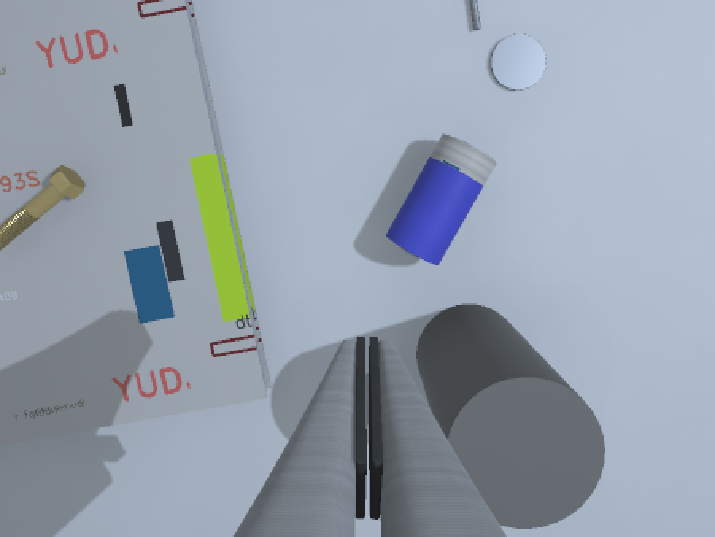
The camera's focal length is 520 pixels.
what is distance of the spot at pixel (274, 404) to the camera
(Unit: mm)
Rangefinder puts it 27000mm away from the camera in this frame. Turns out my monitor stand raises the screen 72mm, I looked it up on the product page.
About 254mm, going by the photo. Is 27000mm a typo?

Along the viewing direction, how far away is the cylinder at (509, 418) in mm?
about 165mm

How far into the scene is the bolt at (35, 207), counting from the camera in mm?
about 213mm

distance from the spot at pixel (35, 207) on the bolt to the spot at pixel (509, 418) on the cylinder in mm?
about 199mm

